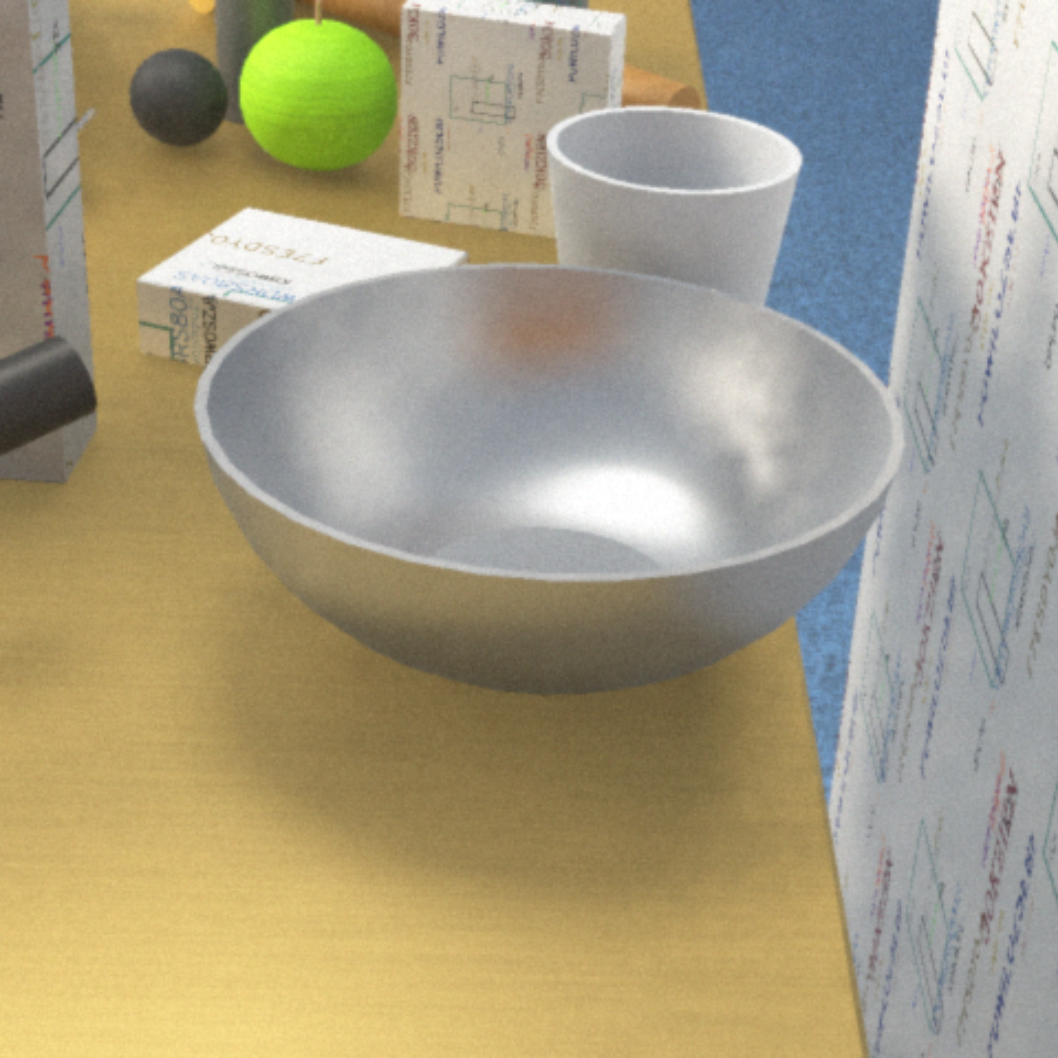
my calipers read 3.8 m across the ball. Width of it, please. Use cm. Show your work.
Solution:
3.8 m can't be right, so I'll go by the picture.
Depth ≈ 84.7 cm
Edges: (131, 96), (225, 96)
Span in pixels = 225 − 131 = 94 px
Focal length ≈ 2070 px
Physical span = depth × span in pixels ÷ focal length = 84.7 × 94 ÷ 2070 = 3.8 cm
